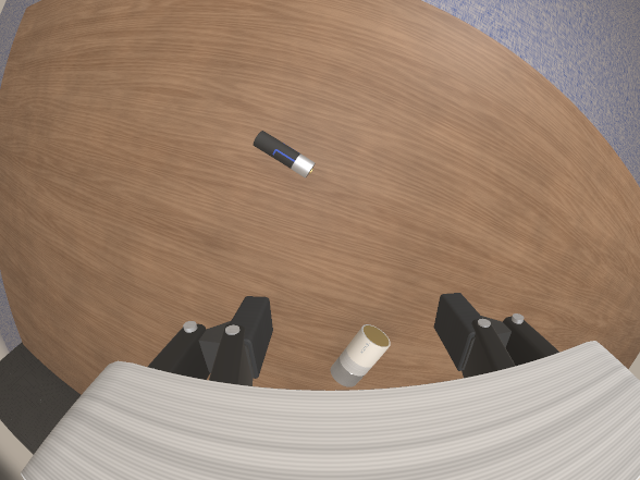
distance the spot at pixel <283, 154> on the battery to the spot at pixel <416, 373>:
27.8 centimetres
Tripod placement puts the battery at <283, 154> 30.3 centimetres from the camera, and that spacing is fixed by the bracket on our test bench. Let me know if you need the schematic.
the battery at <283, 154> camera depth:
30.3 centimetres
